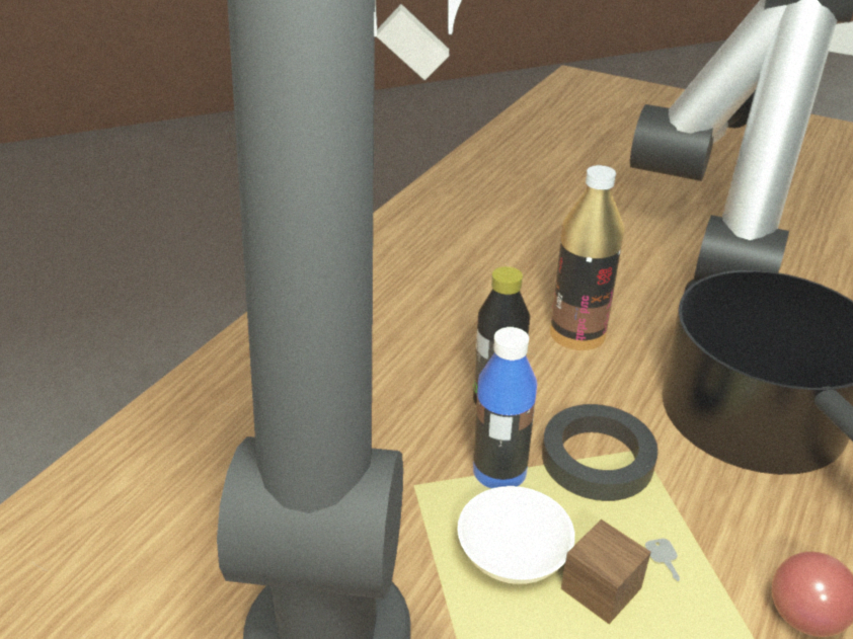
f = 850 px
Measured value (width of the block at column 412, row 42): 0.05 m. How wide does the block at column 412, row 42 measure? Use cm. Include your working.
Actual size = 5.0 cm (your figure)
Answer: 5.0 cm
